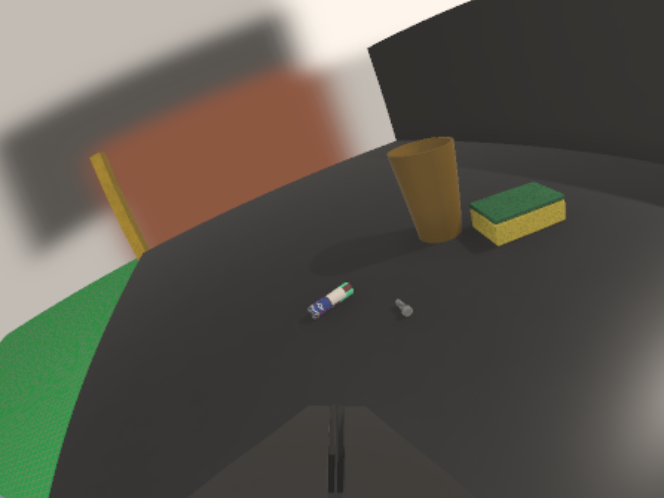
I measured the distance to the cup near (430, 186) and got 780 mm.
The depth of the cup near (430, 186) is 780 mm.
